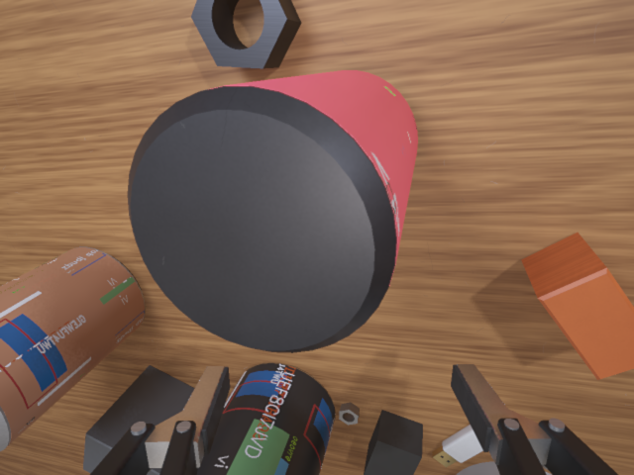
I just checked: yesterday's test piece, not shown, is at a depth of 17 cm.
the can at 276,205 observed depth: 8 cm
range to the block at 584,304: 16 cm
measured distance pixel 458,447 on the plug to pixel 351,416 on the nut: 7 cm
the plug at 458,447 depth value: 25 cm
